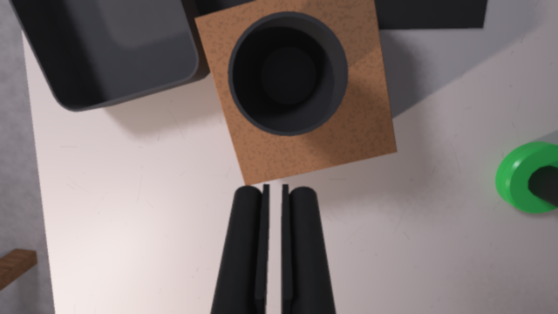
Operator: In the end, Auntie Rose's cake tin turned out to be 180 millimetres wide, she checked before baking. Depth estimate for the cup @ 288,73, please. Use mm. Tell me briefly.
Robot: Measured from the camera, the cup @ 288,73 is 260 millimetres away.
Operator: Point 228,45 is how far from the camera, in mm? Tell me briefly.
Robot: Point 228,45 has a depth from the camera of 259 millimetres.
